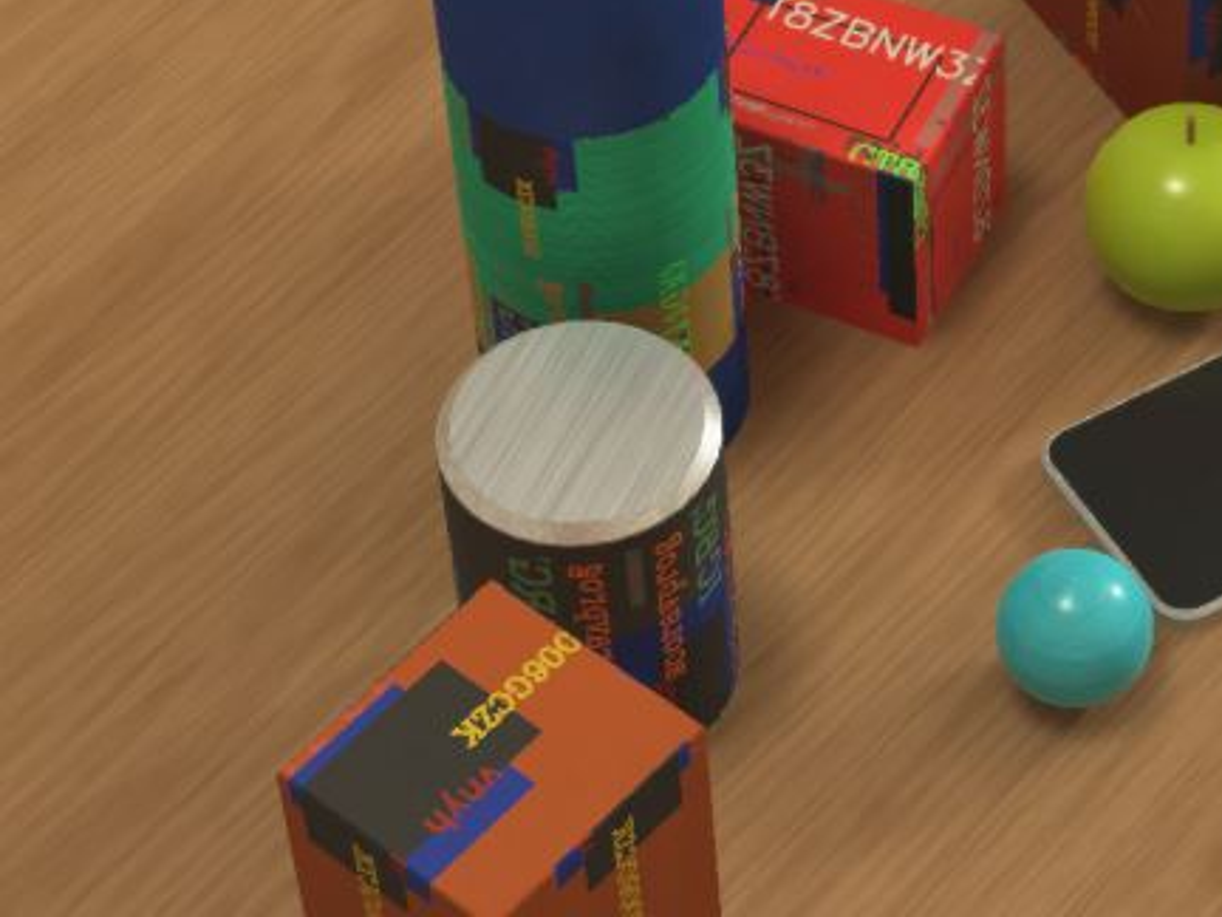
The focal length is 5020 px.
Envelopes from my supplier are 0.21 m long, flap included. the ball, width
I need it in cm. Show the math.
Depth ~ 134.3 cm
Opposite edges: (997, 628), (1152, 628)
Size in the image = 1152 - 997 = 155 px
Real size = depth * size in the image / focal length = 134.3 * 155 / 5020 = 4.1 cm
